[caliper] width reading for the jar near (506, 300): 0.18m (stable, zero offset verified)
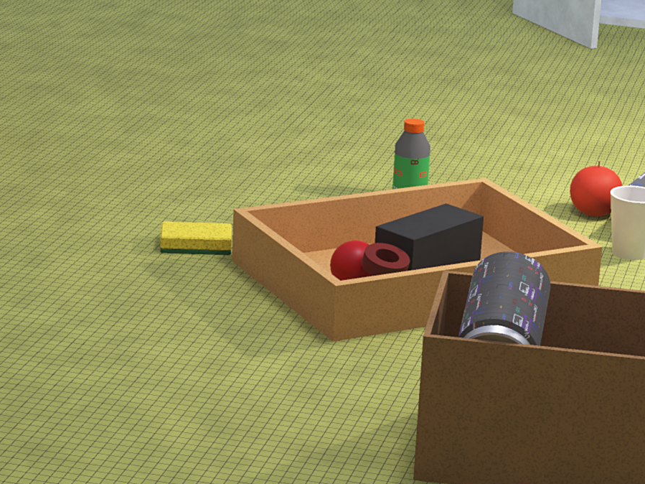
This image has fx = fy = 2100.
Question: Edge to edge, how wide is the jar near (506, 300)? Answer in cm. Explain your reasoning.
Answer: Actual size ~ 18.0 cm (from the question)
There's nothing to calculate: the width is 18.0 cm.
